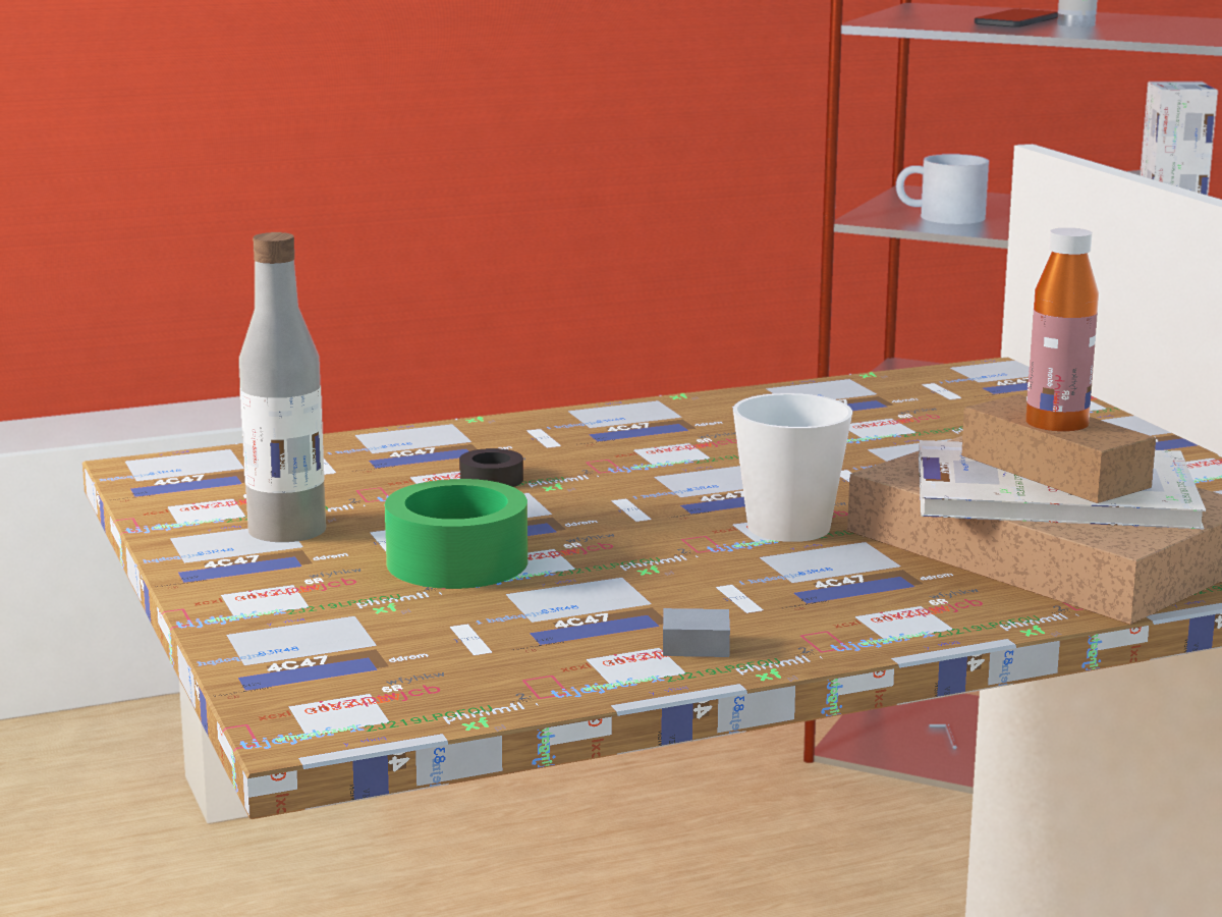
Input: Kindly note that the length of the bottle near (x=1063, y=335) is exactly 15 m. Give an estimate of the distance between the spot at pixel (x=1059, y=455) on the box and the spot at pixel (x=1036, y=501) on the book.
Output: Approximately 4 cm.
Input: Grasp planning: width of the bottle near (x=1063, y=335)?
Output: About 4 cm.
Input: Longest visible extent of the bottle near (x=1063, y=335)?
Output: 15 m can't be right. It looks like about 15 cm.
